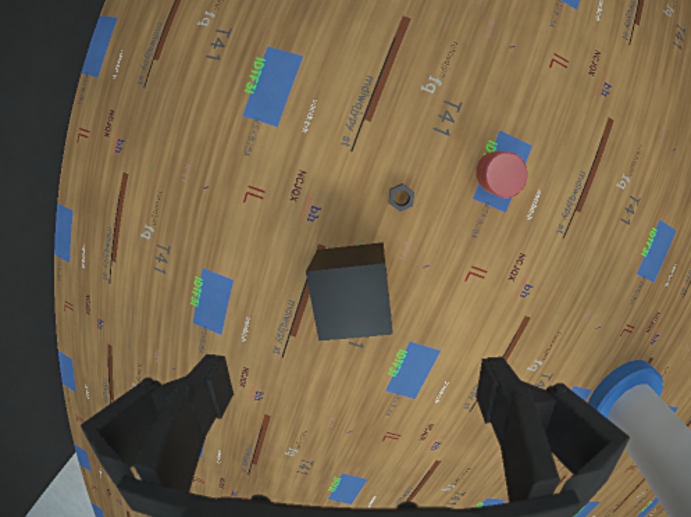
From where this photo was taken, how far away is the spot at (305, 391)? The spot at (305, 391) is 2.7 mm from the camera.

2.7 mm can't be right. It looks like about 303 mm.

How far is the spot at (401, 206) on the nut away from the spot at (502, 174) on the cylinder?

Around 70 mm.

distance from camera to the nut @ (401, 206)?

242 mm or so.

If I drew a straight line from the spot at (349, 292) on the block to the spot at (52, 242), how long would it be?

Looks like 599 mm.

